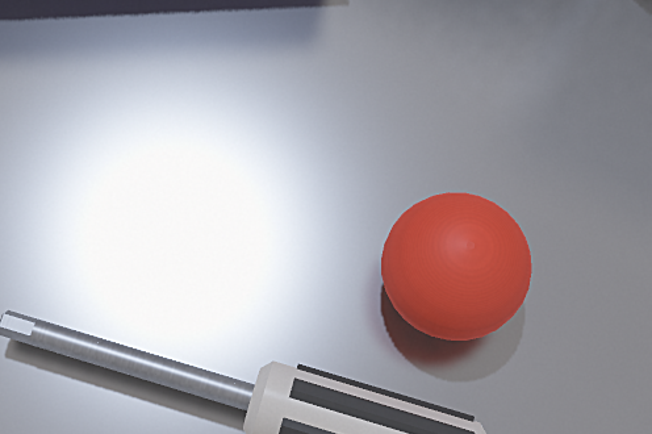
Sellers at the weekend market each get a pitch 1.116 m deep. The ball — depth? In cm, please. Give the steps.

True size ≈ 4.1 cm
Endpoints: (381, 266), (530, 266)
Size in the image = 530 - 381 = 149 px
Focal length ≈ 1150 px
Distance from the camera = focal length * true size / size in the image = 1150 * 4.1 / 149 = 31.6 cm
